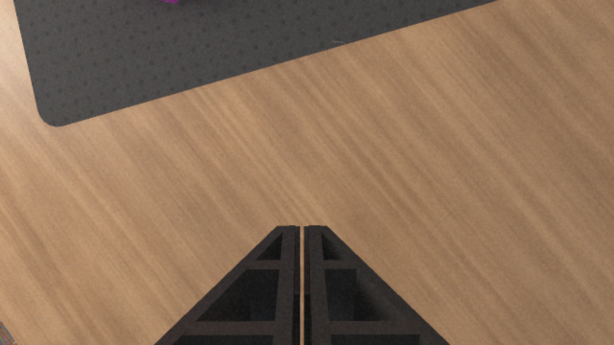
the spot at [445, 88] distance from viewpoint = 21.7 cm
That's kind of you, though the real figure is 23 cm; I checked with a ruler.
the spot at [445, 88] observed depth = 23 cm
